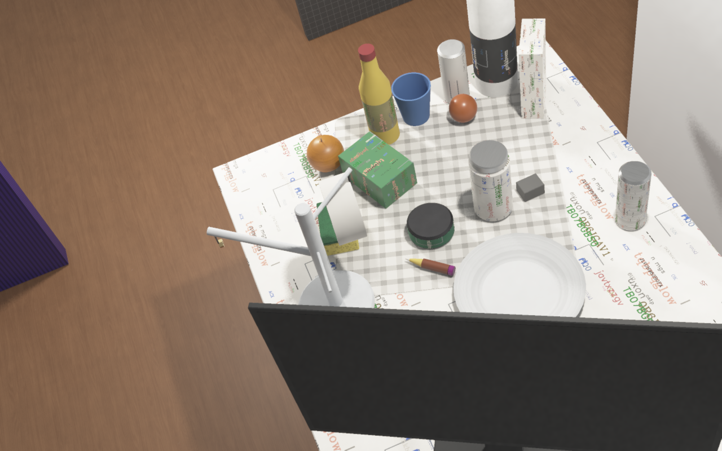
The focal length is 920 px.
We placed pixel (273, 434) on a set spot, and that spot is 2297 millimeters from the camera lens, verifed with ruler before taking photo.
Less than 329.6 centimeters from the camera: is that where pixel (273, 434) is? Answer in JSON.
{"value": true}
